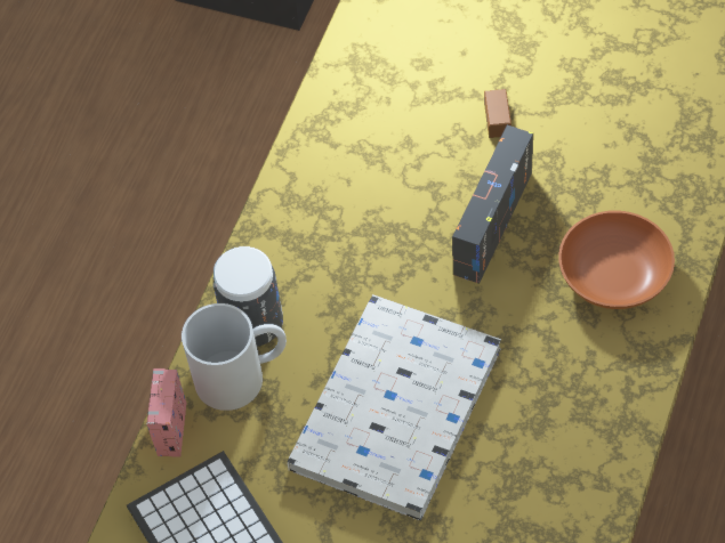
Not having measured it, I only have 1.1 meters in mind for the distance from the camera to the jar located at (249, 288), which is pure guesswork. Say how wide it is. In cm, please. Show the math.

Depth ≈ 212.6 cm
Opposite edges: (216, 295), (276, 284)
Apparent size = sqrt((276 - 216)^2 + (295 - 284)^2) = 61 px
Focal length ≈ 1820 px
Real size = depth * apparent size / focal length = 212.6 * 61 / 1820 = 7.1 cm
